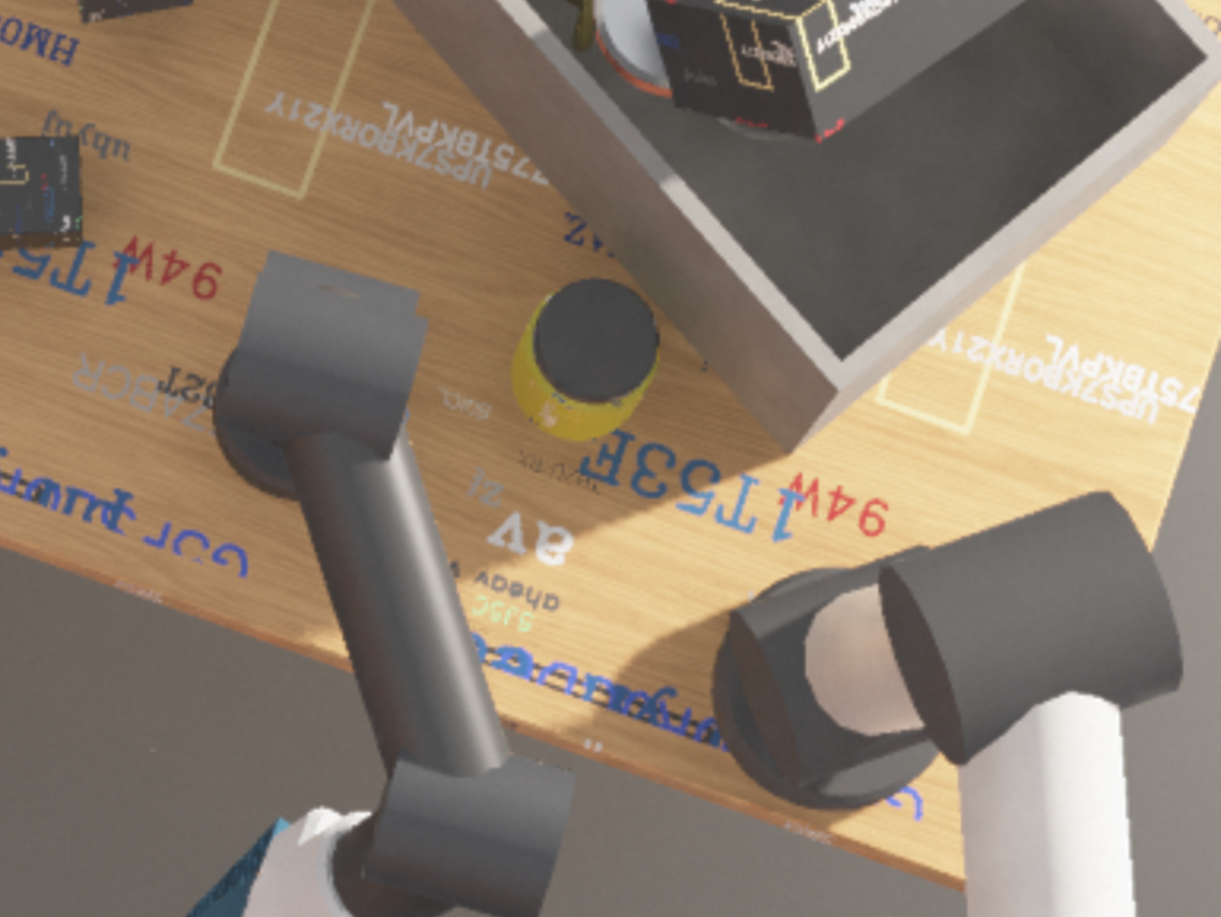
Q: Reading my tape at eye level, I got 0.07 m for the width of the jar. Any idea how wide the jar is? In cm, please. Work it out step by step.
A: Physical size = 7.0 cm (given)
Answer: 7.0 cm
